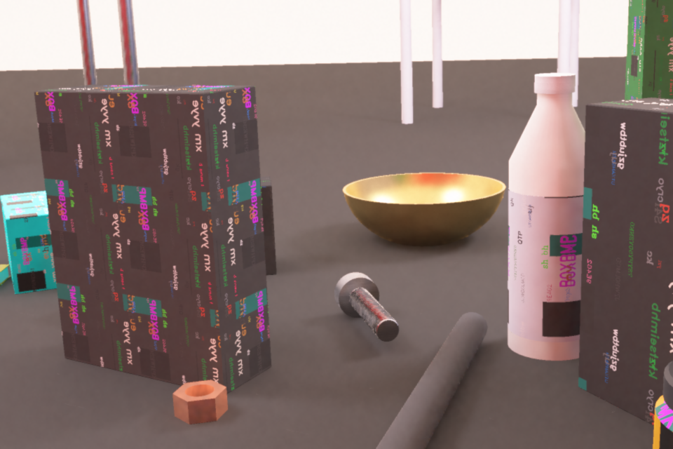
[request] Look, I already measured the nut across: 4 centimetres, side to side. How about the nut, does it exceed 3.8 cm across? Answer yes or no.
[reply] yes
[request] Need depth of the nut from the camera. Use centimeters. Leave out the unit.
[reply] 65.7
